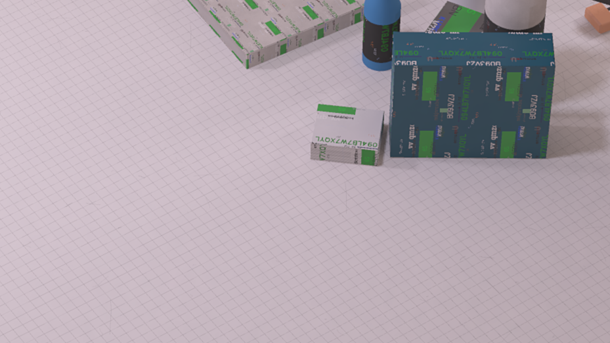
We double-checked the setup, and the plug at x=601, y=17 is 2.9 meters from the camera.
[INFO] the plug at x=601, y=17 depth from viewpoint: 2.9 meters
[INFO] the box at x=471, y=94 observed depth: 2.7 meters
